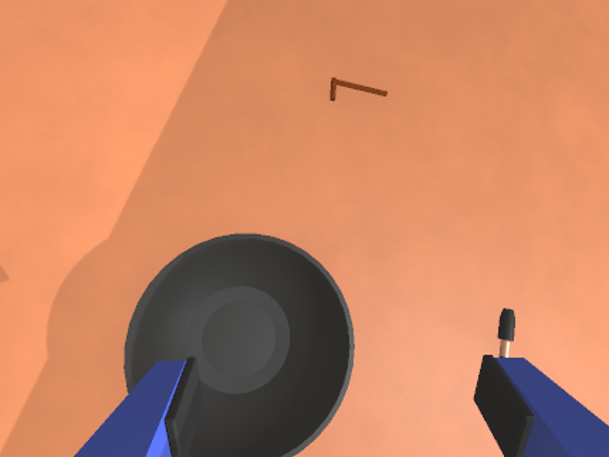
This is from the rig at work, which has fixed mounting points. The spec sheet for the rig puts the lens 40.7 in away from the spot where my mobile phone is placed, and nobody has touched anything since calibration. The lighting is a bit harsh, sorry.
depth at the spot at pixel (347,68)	11.7 in.
